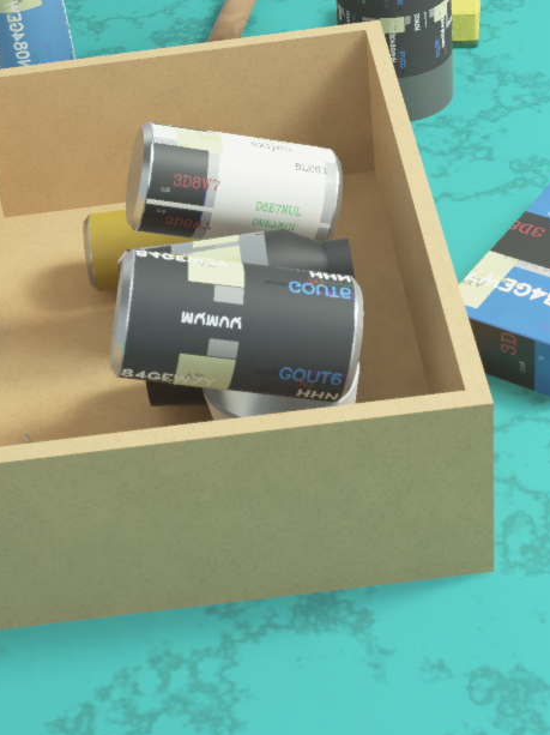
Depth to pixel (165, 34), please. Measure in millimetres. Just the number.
1276
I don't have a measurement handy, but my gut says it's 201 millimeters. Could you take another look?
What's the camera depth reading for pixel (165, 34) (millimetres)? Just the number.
1276
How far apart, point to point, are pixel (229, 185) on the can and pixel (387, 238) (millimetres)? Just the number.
191
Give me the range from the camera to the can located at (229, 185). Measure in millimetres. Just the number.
849
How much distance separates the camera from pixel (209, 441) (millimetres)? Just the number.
703
